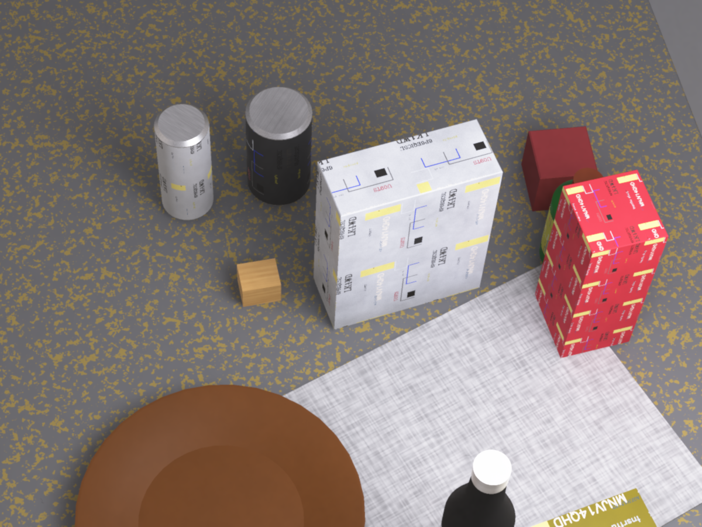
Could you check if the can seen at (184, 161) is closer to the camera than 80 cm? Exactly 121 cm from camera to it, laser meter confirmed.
no

